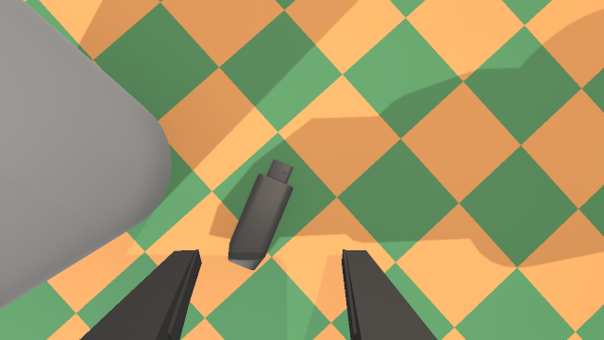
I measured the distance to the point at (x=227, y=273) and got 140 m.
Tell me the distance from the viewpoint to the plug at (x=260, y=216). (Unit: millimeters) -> approx. 128 mm
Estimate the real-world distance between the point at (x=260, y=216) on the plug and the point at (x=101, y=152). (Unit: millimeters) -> approx. 66 mm
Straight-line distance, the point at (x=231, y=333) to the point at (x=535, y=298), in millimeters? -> approx. 121 mm
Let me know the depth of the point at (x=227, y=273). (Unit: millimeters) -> It looks closer to 135 mm, so I'd double-check that 140 m.
